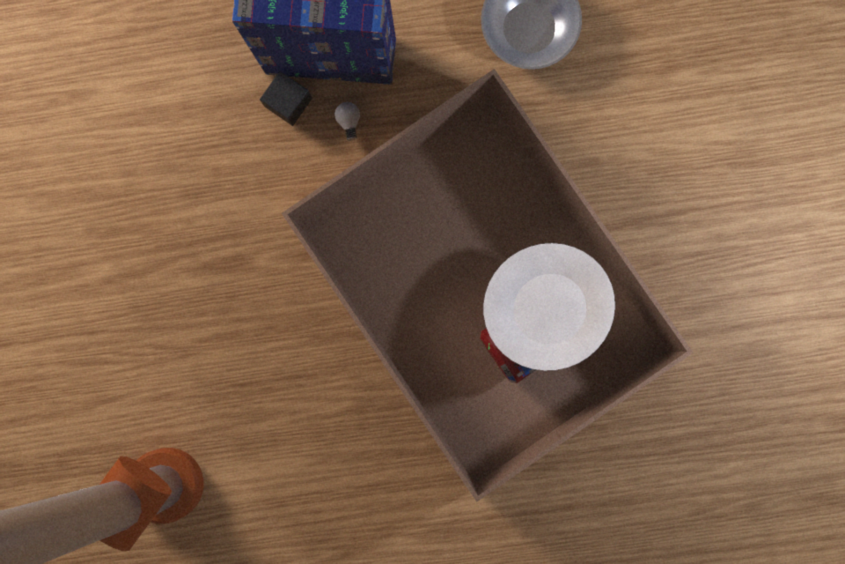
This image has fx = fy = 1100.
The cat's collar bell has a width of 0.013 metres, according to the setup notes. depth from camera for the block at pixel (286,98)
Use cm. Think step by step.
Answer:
True size ~ 5.2 cm
Edge pixels: (268, 86), (303, 110)
Size in the image = sqrt((303 - 268)**2 + (110 - 86)**2) = 42 px
Depth = focal length * true size / size in the image = 1100 * 5.2 / 42 = 136.2 cm
